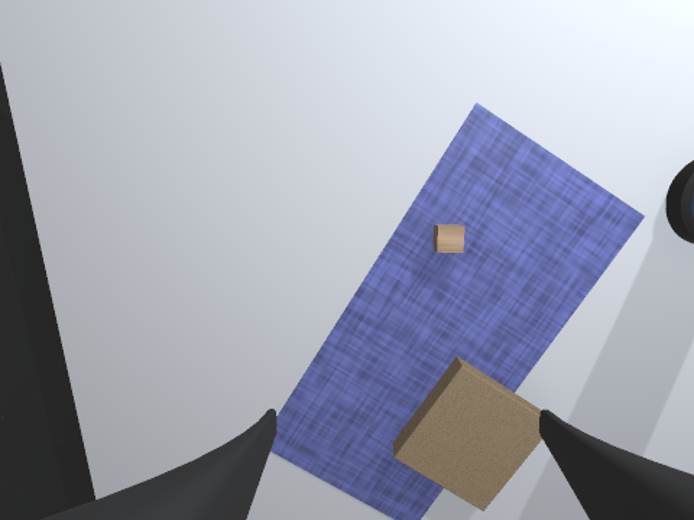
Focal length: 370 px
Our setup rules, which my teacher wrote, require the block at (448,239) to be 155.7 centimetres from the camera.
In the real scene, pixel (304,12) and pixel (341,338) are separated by 31.7 centimetres, point to point.
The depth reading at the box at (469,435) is 36.9 centimetres.
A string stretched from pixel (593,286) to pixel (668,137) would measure 15.9 centimetres.
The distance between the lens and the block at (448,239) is 34 centimetres.
